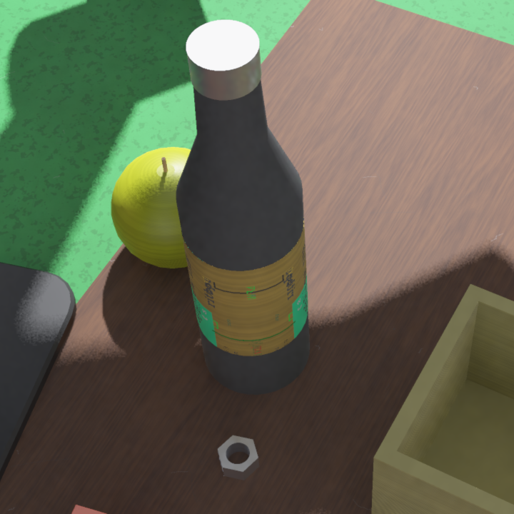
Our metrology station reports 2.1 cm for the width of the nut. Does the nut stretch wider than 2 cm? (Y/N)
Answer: Y.
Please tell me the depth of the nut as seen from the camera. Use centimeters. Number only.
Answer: 69.6
